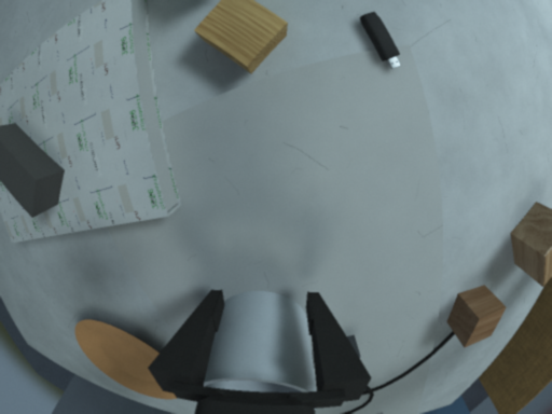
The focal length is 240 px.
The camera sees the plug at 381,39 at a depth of 0.12 m.
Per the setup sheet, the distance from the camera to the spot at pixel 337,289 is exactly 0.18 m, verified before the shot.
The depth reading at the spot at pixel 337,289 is 0.18 m.
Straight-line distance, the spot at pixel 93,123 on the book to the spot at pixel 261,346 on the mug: 0.172 m.
